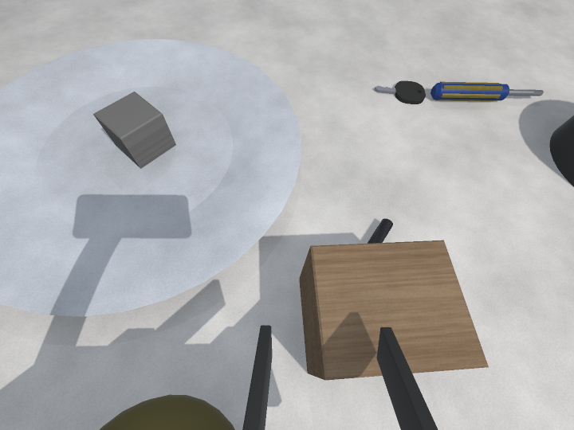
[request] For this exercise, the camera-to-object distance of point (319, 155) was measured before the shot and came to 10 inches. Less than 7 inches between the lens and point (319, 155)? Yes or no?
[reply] No
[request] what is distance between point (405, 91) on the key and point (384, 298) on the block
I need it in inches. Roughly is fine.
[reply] About 10 inches
